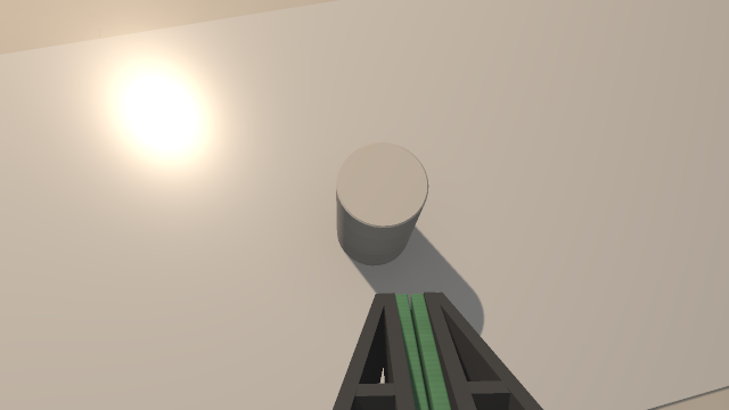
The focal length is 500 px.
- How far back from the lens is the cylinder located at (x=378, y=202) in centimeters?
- 19.1 cm
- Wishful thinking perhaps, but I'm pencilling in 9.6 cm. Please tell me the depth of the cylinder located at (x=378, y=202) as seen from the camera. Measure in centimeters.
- 19.1 cm
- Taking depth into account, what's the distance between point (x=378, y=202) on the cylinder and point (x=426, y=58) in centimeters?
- 13.2 cm
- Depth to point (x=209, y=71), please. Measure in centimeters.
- 27.9 cm
